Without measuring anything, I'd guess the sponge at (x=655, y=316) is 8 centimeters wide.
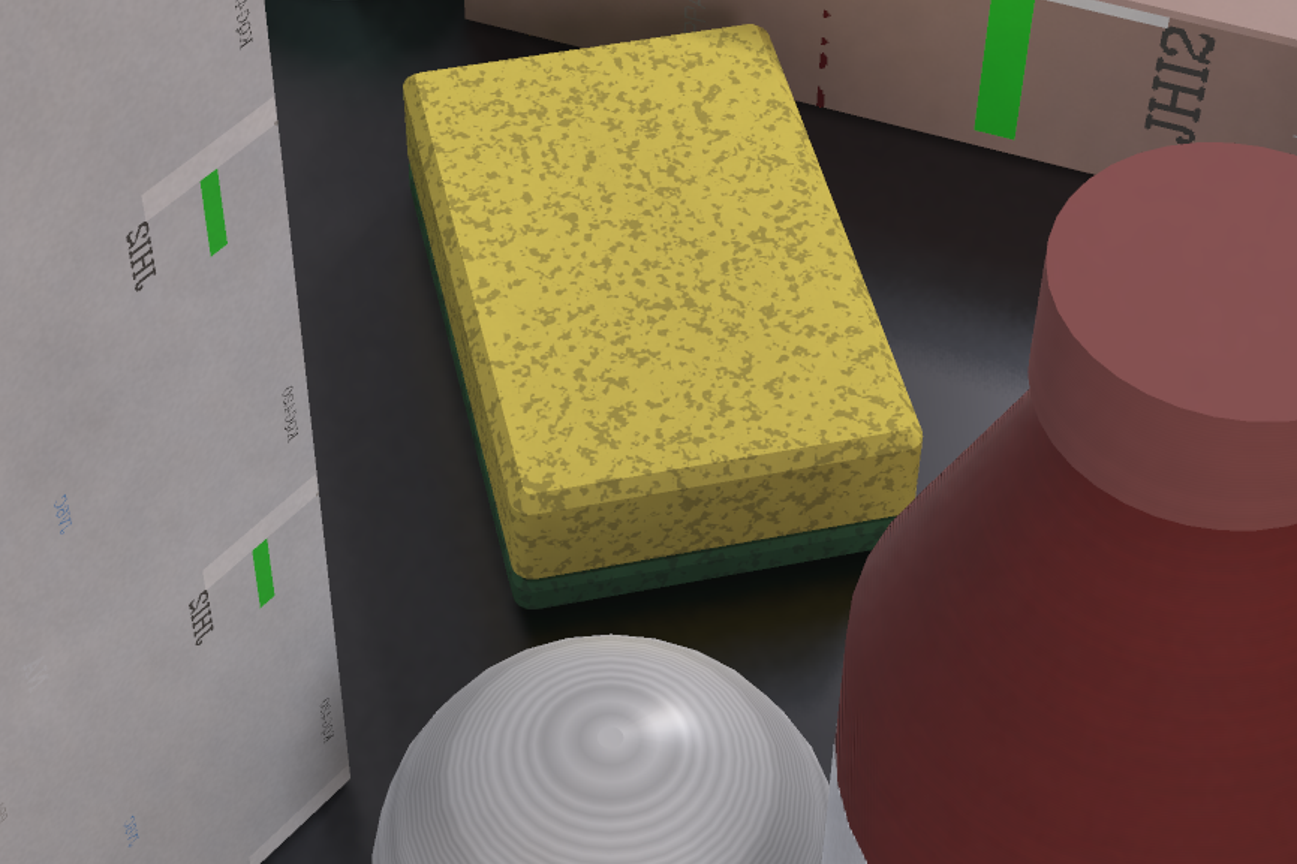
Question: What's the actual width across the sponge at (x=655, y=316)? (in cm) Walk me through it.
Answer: Depth ≈ 42.7 cm
Edges: (454, 359), (854, 259)
Size in pixels = √((854 - 454)² + (359 - 259)²) = 412 px
Focal length ≈ 2930 px
True size = depth · size in pixels / focal length = 42.7 · 412 / 2930 = 6.0 cm
